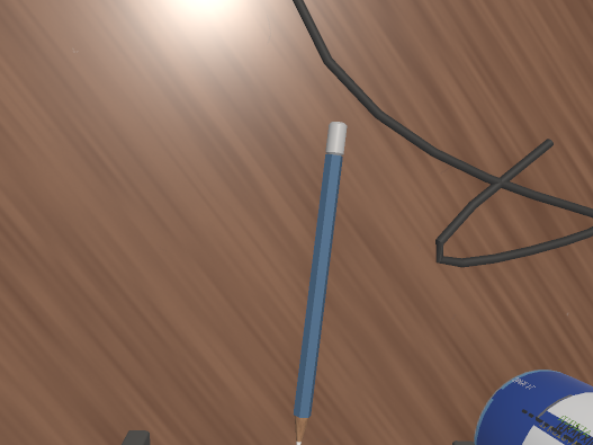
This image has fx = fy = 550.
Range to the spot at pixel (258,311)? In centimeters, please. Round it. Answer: 23 cm
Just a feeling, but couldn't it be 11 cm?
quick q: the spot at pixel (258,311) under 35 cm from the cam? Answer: yes
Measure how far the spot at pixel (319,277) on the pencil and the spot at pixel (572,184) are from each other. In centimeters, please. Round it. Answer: 13 cm
